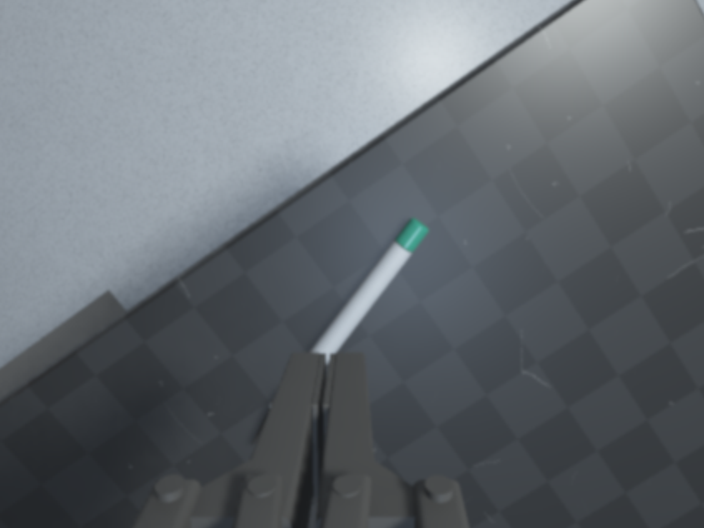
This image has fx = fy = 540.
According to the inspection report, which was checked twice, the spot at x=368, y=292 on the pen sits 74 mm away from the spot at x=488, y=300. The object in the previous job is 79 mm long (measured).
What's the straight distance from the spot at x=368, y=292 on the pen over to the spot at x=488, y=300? 74 mm
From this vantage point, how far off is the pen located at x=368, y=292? 310 mm
